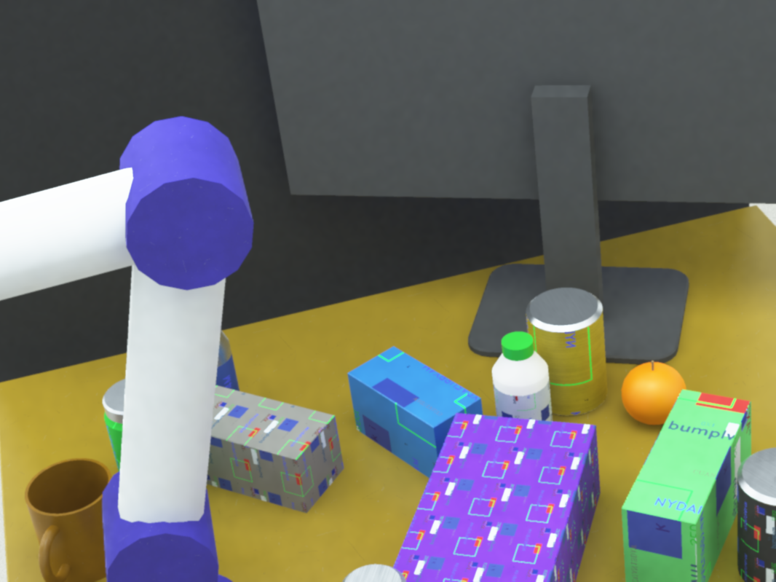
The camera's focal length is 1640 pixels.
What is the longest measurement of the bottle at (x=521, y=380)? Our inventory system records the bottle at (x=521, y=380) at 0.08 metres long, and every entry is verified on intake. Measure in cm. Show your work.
Real size ≈ 8.0 cm (your figure)
No estimate is needed, so the answer is 8.0 cm.
